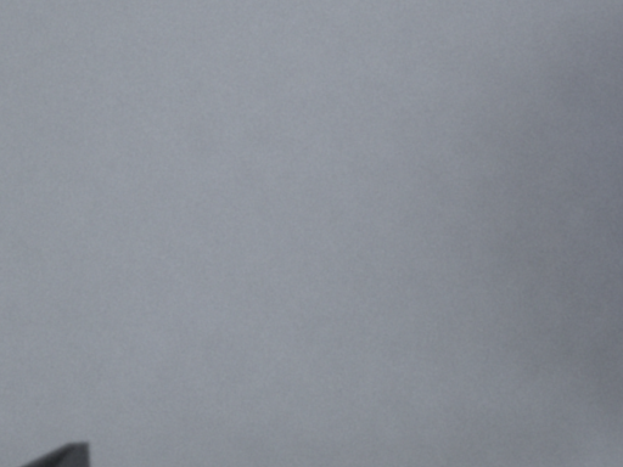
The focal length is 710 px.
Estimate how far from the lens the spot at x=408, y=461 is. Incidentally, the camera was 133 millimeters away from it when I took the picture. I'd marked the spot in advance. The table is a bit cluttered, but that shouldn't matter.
133 millimeters
